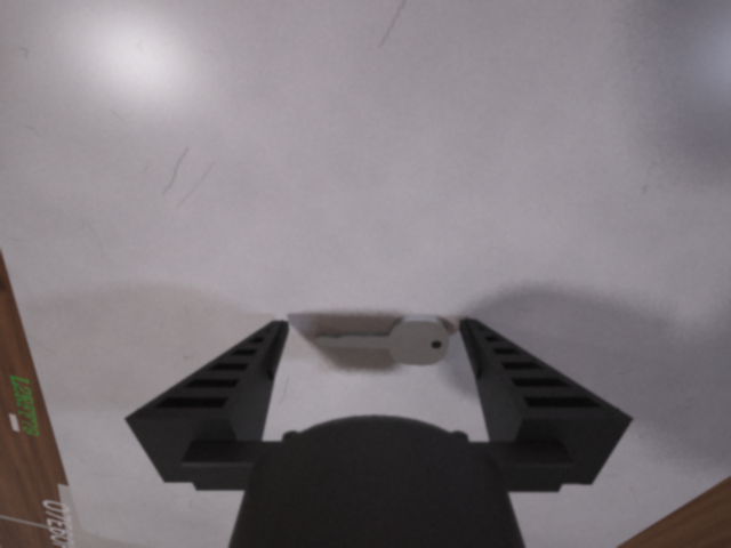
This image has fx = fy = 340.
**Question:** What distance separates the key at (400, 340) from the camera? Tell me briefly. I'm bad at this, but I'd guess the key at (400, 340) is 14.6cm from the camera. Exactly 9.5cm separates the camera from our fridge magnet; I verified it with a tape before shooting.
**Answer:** Maybe 12.7cm.

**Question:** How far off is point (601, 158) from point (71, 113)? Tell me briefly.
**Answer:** The distance is about 14.8cm.

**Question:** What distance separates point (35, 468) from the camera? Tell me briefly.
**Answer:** Roughly 20.2cm.

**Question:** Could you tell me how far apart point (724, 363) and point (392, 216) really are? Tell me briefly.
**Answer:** Around 13.7cm, point to point.

